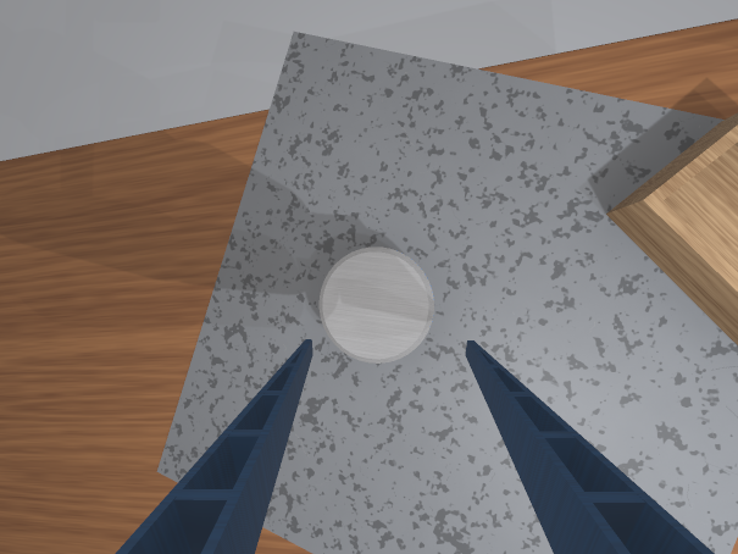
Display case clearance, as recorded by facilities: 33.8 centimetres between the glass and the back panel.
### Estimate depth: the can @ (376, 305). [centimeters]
20.3 centimetres

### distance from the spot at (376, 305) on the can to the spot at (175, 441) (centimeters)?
24.1 centimetres

